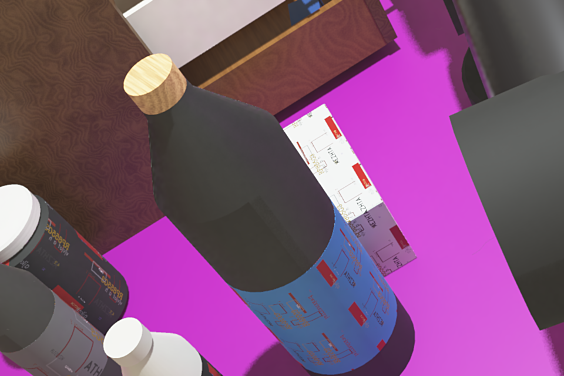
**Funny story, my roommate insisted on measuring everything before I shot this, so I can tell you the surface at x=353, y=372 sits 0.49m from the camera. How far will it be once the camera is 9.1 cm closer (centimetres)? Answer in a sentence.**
It works out to 39.9 cm.

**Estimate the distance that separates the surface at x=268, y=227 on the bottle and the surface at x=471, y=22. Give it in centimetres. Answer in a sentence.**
I get 12.1 cm.

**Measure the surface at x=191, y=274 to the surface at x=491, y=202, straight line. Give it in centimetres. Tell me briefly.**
Straight line: 36.3 cm.

